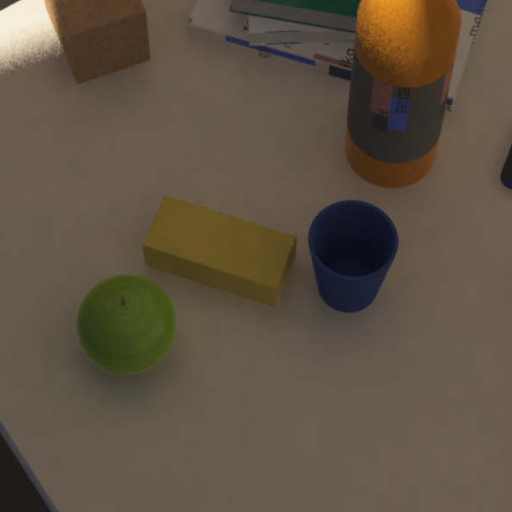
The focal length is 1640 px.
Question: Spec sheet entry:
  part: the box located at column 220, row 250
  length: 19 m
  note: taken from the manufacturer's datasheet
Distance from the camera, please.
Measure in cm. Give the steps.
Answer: 19 m can't be right, so I'll go by the picture.
Real size ≈ 11.3 cm
Endpoints: (150, 228), (289, 273)
Apparent size = √((289 - 150)² + (273 - 228)²) = 146 px
Depth = focal length × real size / apparent size = 1640 × 11.3 / 146 = 126.9 cm
